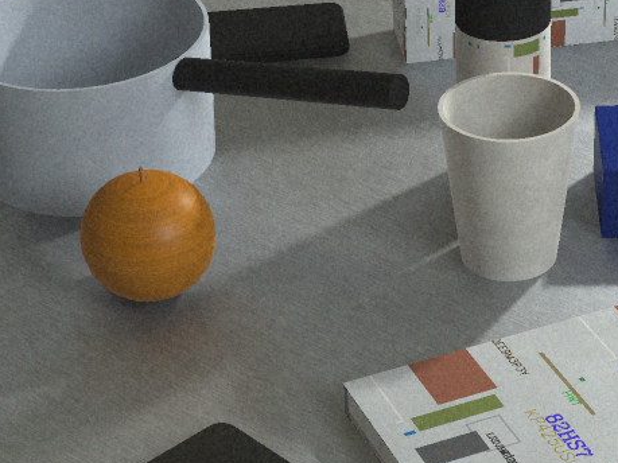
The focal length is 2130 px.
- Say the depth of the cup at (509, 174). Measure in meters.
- Looks like 1.25 m.
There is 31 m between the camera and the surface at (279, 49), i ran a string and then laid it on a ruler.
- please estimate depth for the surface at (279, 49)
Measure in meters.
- Roughly 1.55 m. The 31 m figure must have the wrong number or unit.
